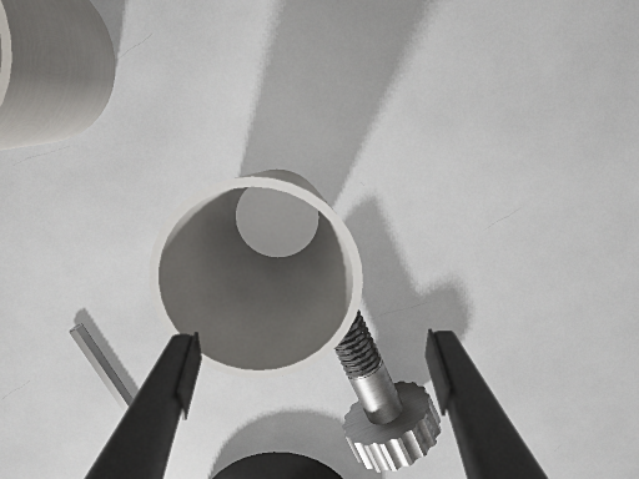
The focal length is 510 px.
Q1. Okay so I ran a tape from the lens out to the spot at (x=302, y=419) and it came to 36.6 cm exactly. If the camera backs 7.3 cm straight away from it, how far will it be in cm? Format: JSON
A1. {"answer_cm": 43.9}

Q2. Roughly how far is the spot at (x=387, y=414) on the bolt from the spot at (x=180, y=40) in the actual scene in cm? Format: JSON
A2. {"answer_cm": 26}

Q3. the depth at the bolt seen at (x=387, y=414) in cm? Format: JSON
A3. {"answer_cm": 31.7}

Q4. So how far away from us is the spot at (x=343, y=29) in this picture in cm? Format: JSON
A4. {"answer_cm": 29.8}

